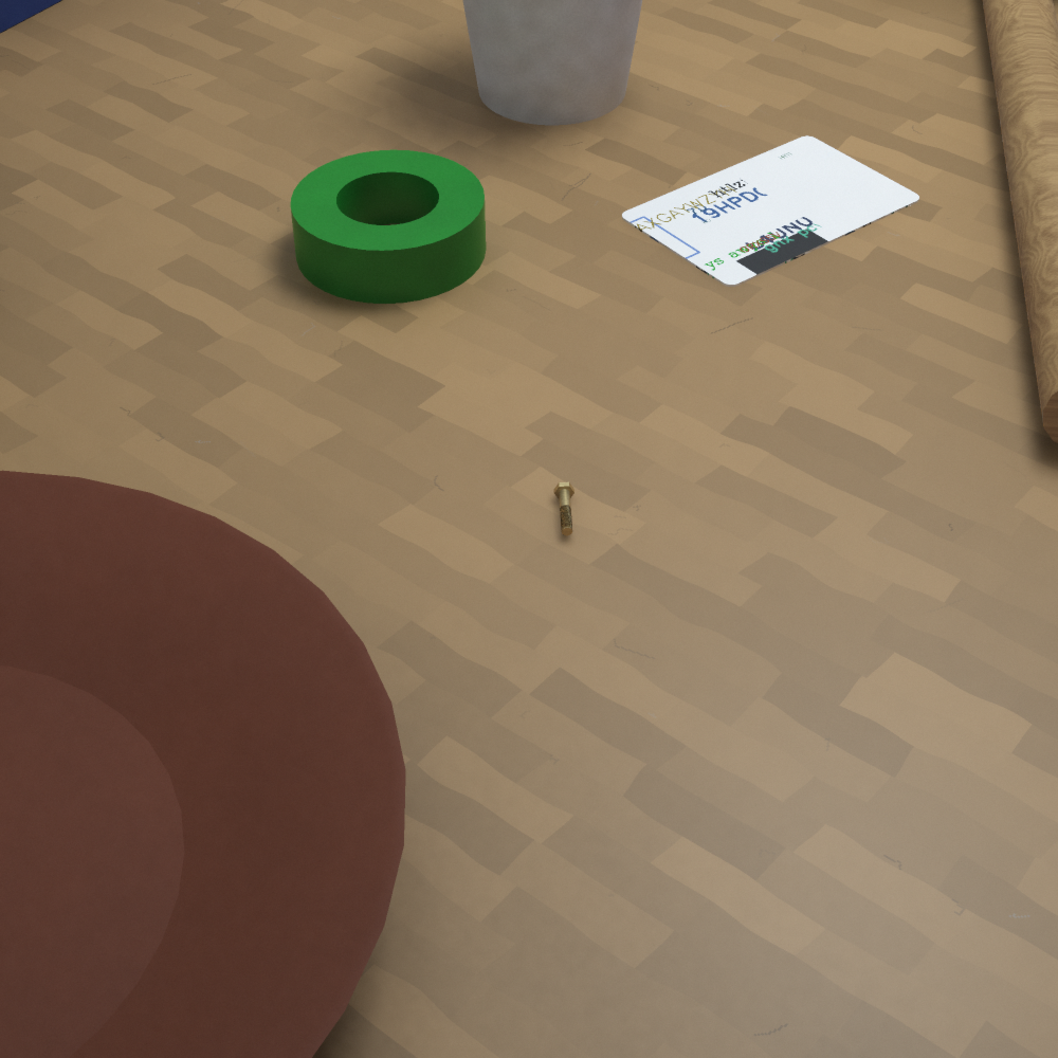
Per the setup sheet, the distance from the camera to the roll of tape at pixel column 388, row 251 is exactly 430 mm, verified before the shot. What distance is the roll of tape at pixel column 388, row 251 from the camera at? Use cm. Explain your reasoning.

Depth ≈ 43.0 cm (your figure)
Answer: 43.0 cm
